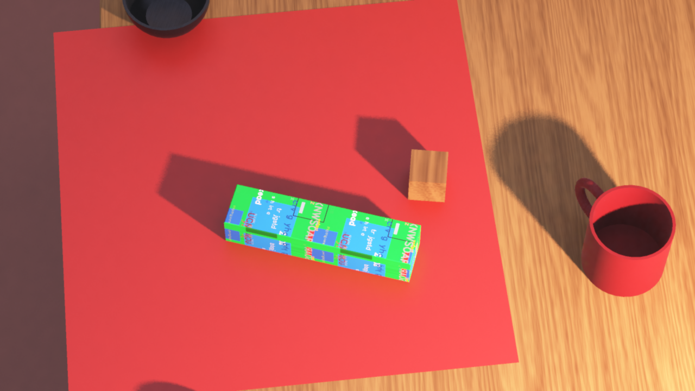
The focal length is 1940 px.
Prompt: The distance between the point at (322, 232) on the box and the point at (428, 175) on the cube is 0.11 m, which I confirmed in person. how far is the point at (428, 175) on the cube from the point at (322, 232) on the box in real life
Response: 0.11 m

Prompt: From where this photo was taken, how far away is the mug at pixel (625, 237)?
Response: roughly 1.73 m

